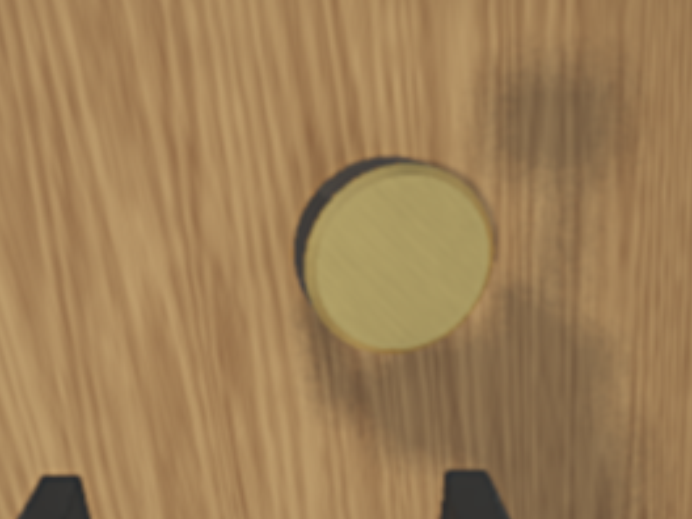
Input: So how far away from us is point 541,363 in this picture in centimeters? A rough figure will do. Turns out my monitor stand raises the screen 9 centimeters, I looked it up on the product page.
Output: 39
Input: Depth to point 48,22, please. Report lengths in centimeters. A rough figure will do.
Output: 29
